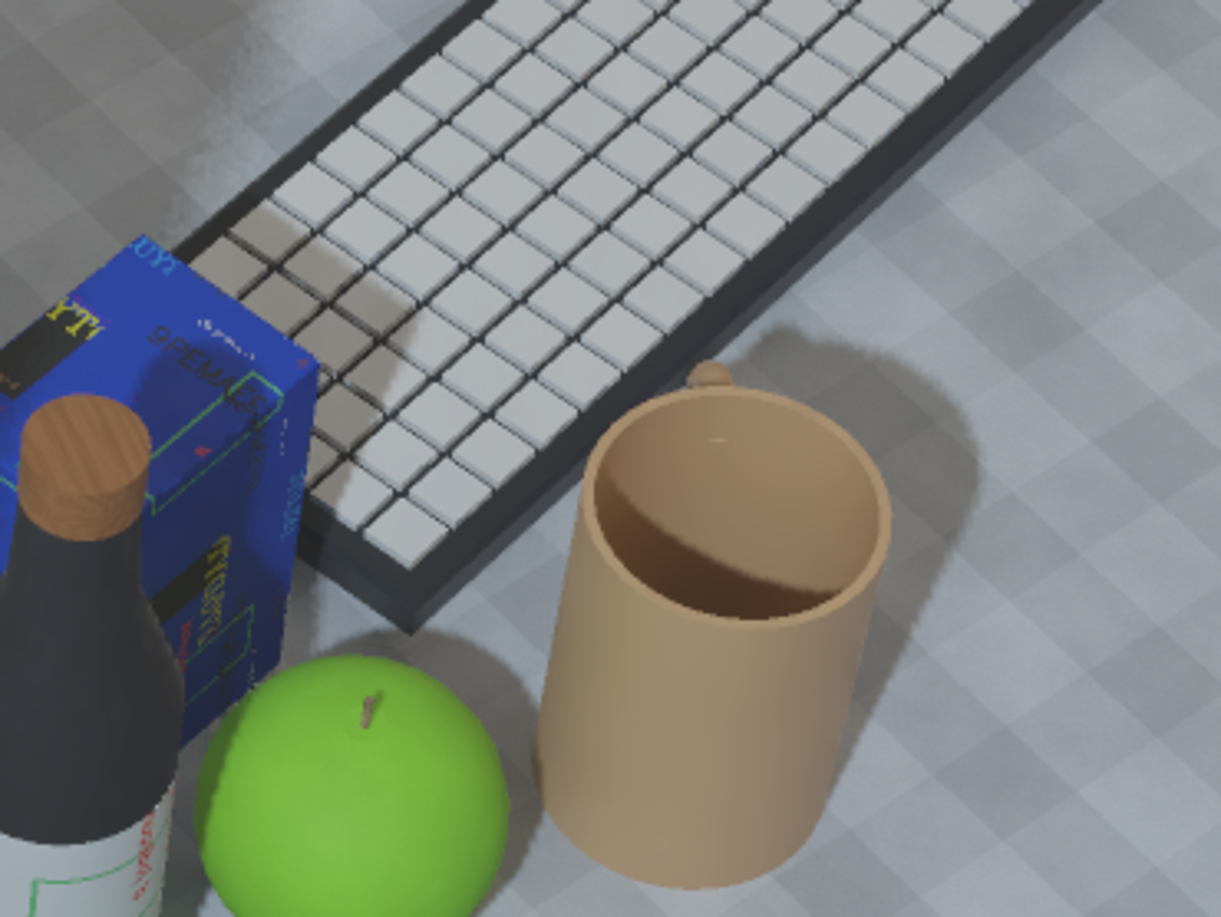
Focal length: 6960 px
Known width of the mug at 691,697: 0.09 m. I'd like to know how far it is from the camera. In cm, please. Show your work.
True size = 9.0 cm (from the question)
Edge pixels: (561, 592), (856, 666)
Size in pixels = √((856 − 561)² + (666 − 592)²) = 304 px
Distance from the camera = focal length × true size / size in pixels = 6960 × 9.0 / 304 = 206.1 cm
